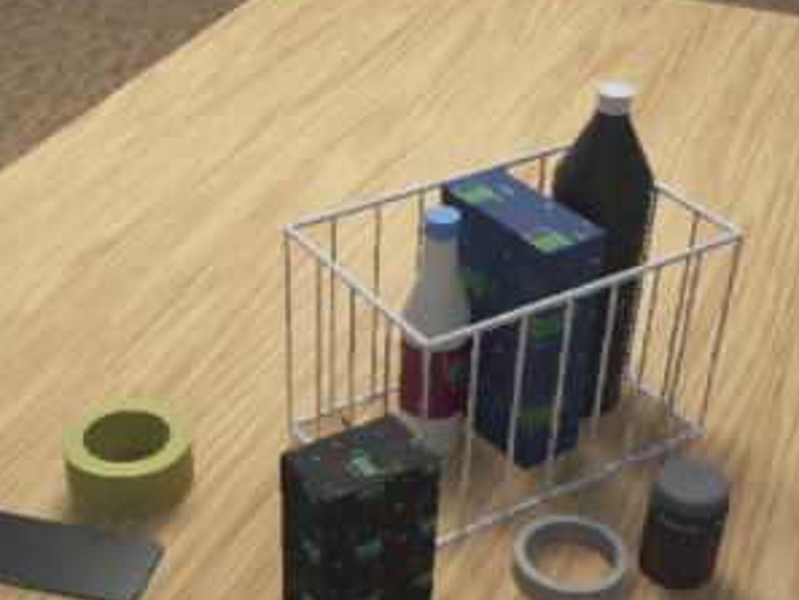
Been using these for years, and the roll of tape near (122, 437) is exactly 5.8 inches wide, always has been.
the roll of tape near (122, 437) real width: 5.8 inches
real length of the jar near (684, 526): 5.7 inches
